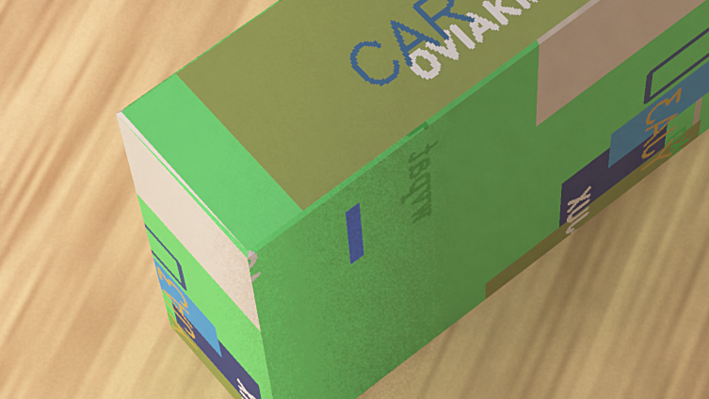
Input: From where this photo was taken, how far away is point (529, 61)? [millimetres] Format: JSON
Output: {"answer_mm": 483}
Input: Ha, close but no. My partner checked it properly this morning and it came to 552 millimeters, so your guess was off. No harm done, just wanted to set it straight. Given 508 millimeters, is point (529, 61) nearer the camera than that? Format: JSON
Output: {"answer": false}
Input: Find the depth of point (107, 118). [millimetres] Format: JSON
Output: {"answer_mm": 672}
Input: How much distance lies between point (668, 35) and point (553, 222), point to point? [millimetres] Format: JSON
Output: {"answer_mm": 64}
